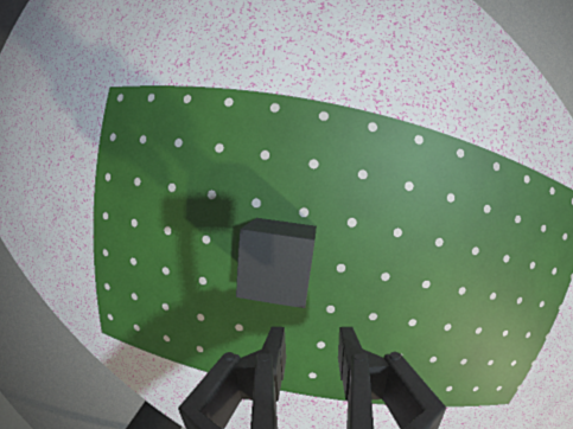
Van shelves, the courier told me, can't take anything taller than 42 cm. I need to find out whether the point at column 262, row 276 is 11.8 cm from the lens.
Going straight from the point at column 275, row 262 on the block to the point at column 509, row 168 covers 20.5 cm.
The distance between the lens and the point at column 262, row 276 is 17.5 cm.
